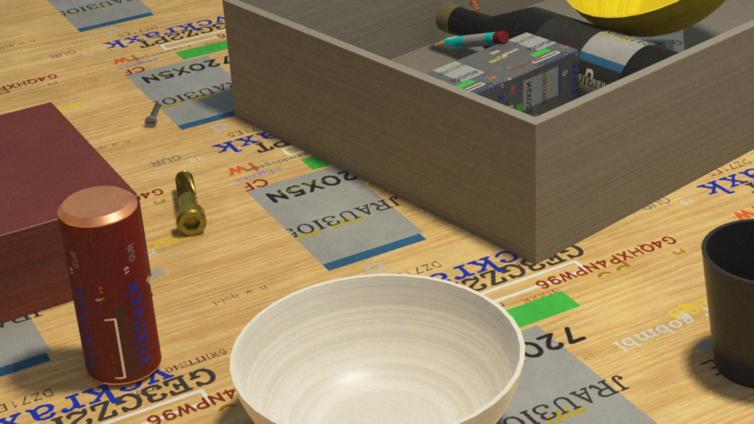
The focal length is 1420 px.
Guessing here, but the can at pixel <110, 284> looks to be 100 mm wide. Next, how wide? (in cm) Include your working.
Depth ≈ 95.8 cm
Edges: (72, 292), (149, 279)
Size in pixels = √((149 − 72)² + (292 − 279)²) = 78 px
Actual size = depth × size in pixels / focal length = 95.8 × 78 / 1420 = 5.3 cm
